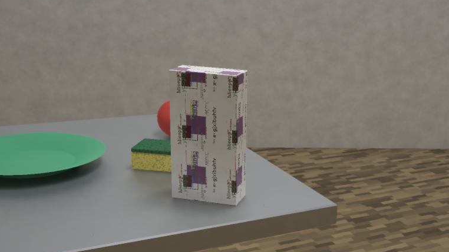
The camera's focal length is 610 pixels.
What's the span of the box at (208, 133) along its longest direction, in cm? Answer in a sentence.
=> It measures roughly 17 centimeters.
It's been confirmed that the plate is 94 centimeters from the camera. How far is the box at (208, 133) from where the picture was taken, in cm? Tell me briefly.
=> Depth: 77 centimeters.
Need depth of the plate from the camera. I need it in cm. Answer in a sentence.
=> The answer is 94 centimeters.
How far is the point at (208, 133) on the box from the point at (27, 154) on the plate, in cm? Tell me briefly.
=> Straight line: 35 centimeters.
